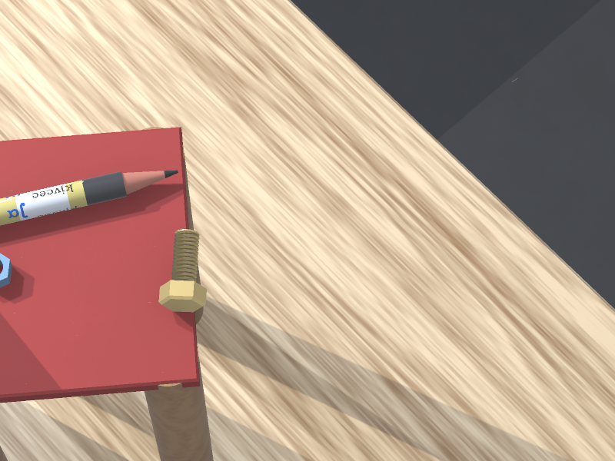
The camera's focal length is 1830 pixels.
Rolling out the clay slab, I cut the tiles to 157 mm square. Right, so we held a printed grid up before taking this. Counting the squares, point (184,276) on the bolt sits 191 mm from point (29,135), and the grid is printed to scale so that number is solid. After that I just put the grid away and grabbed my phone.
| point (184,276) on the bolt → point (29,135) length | 191 mm |
